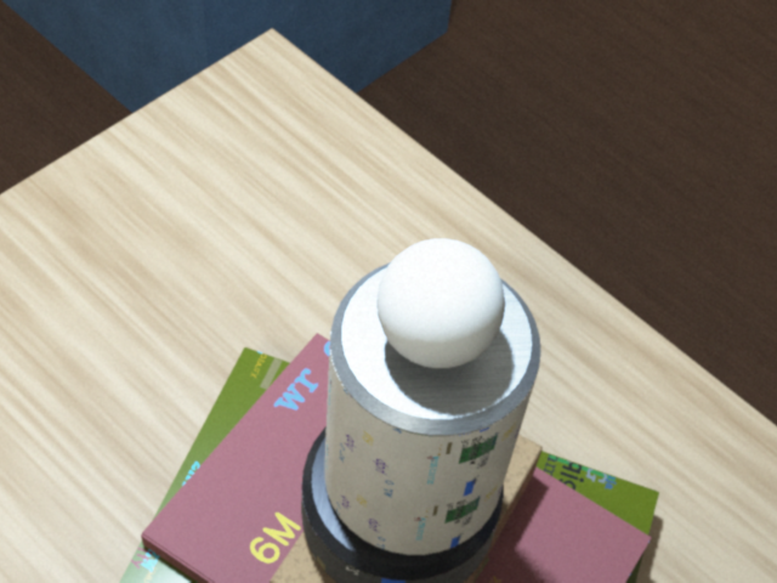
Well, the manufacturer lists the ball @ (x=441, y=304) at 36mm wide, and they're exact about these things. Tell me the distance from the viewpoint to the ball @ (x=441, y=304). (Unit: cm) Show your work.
Actual size = 3.6 cm (from the question)
Endpoints: (376, 303), (505, 303)
Size in the image = 505 - 376 = 129 px
Focal length ≈ 1240 px
Depth = focal length × actual size / size in the image = 1240 × 3.6 / 129 = 34.6 cm
